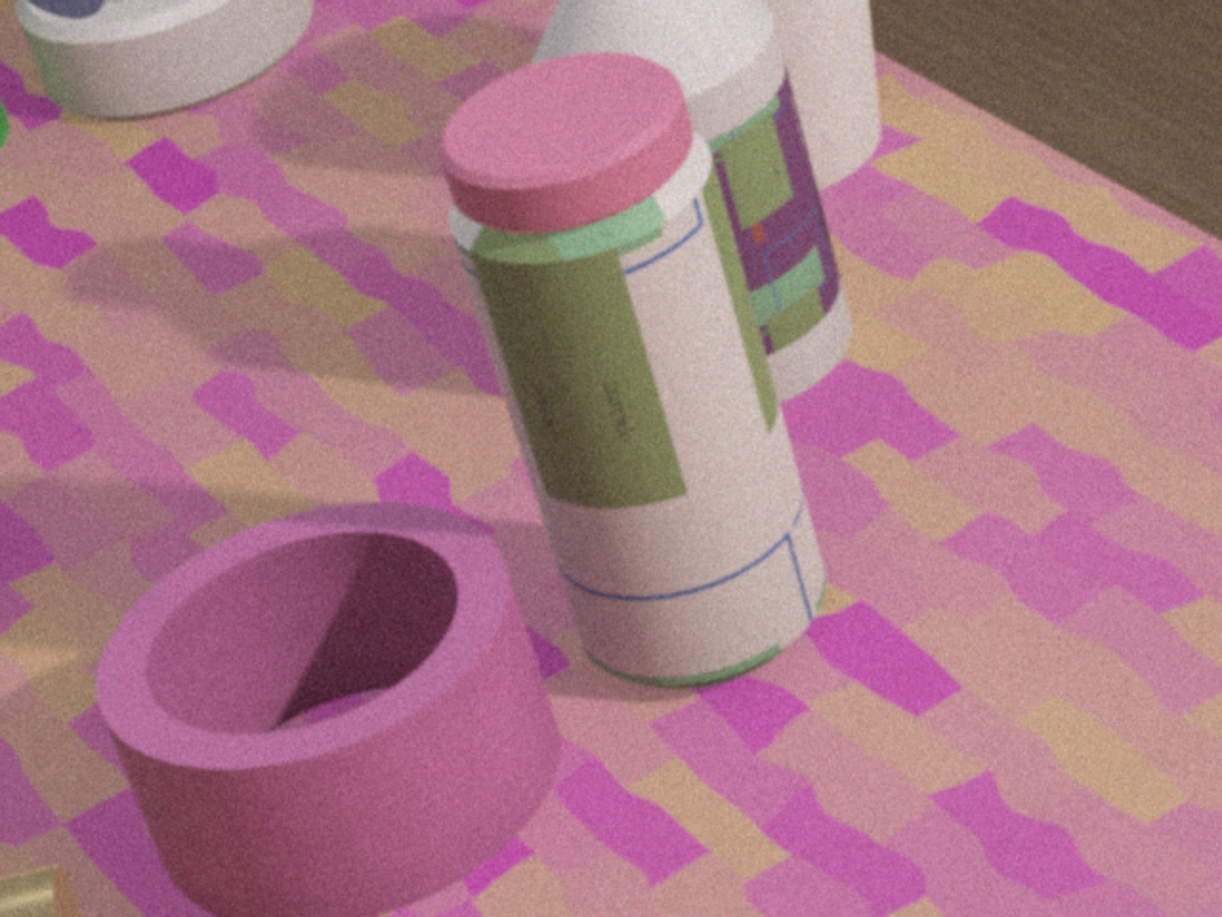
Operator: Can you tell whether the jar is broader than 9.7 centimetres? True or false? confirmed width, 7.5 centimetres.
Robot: false
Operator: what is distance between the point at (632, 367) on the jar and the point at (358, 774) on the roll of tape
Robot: 13.7 centimetres
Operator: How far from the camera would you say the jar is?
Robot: 113.3 centimetres
